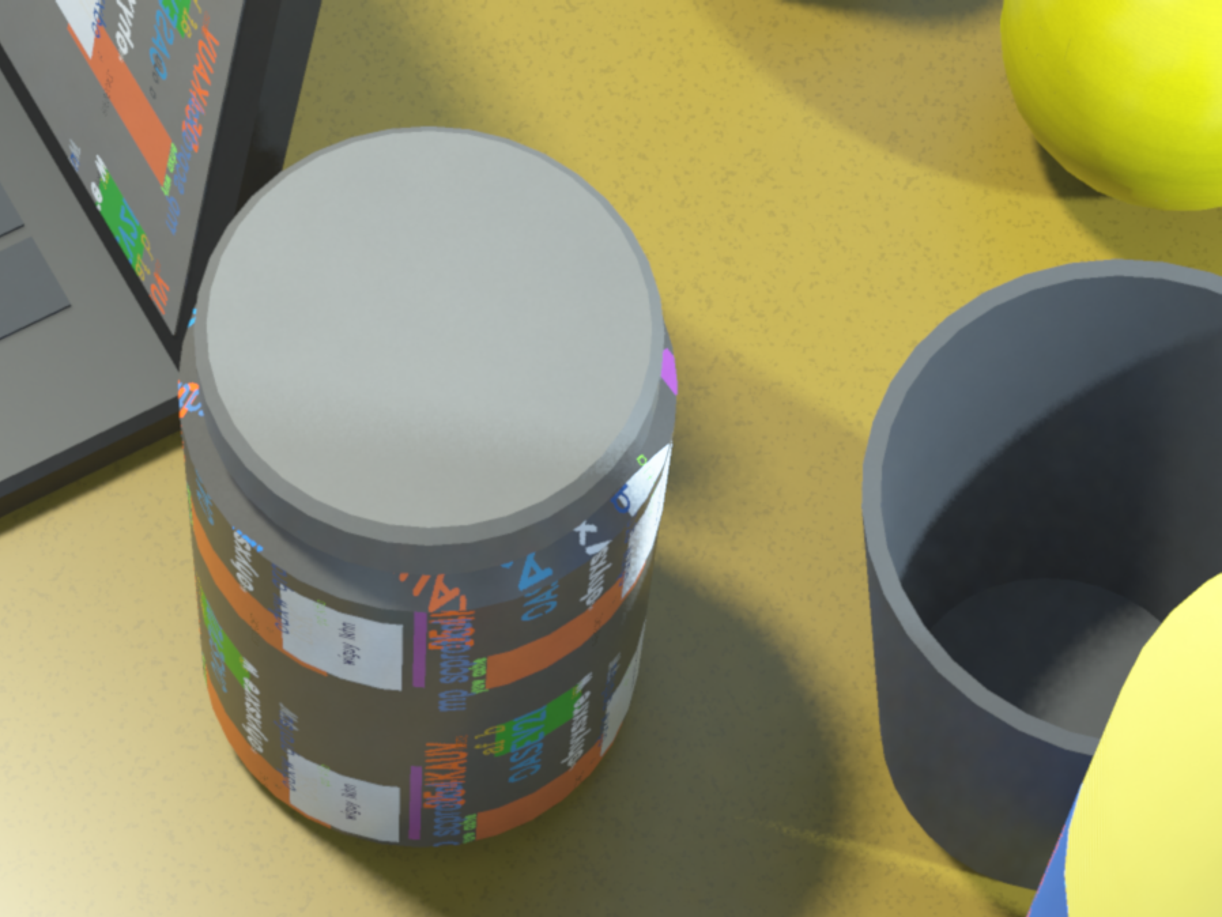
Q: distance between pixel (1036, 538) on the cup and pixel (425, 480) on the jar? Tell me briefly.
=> roughly 16.1 centimetres
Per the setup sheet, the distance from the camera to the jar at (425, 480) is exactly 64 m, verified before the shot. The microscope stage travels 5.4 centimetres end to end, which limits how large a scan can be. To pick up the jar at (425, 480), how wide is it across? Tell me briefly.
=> That'd be about 7.6 centimetres.
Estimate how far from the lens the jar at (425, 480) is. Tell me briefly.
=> I think there's been a mix-up: it looks like 64.3 centimetres, not 64 m.
